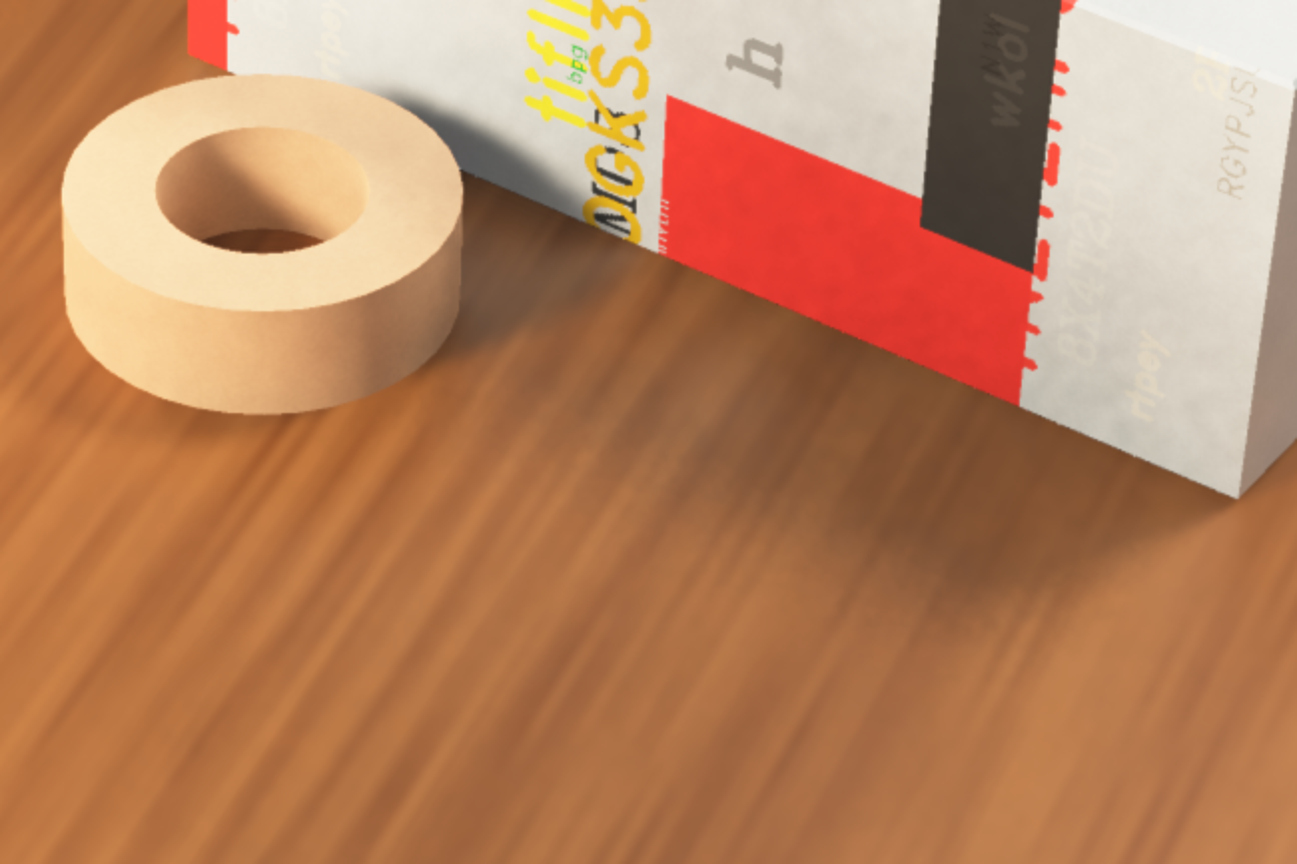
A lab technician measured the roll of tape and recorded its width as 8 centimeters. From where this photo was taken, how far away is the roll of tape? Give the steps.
True span = 8.0 cm (given)
Edges: (64, 244), (459, 244)
Span in the image = 459 - 64 = 395 px
Focal length ≈ 5960 px
Distance = focal length · true span / span in the image = 5960 · 8.0 / 395 = 120.7 cm
